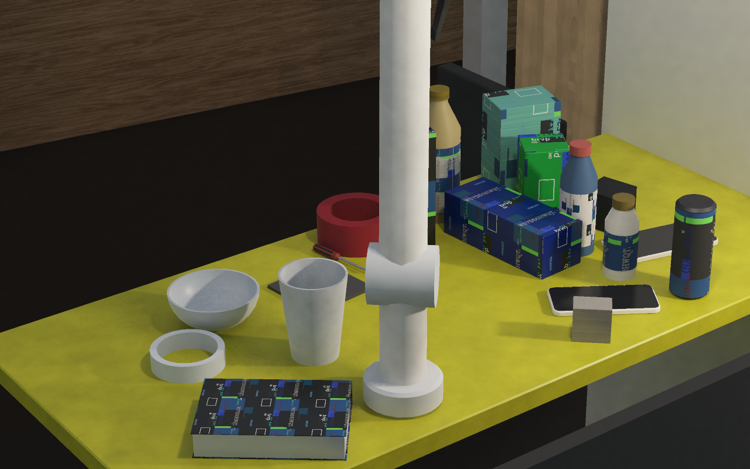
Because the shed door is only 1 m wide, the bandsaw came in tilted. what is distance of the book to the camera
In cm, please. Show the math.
Physical size: about 17.9 cm
Edge pixels: (195, 418), (350, 420)
Size in the image = sqrt((350 - 195)^2 + (420 - 418)^2) = 155 px
Focal length: about 1680 px
Depth = focal length * physical size / size in the image = 1680 * 17.9 / 155 = 194.0 cm
